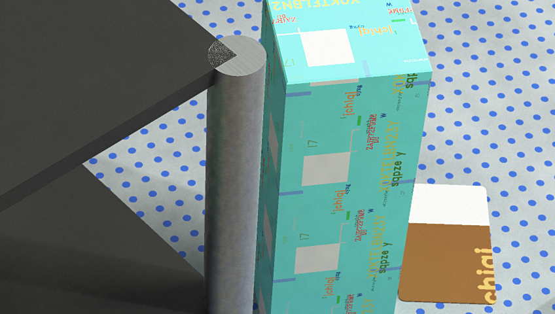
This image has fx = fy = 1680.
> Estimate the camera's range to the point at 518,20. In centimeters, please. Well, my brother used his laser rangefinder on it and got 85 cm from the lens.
85
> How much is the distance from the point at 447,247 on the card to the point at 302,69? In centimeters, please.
18.6
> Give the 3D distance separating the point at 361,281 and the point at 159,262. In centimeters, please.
12.4
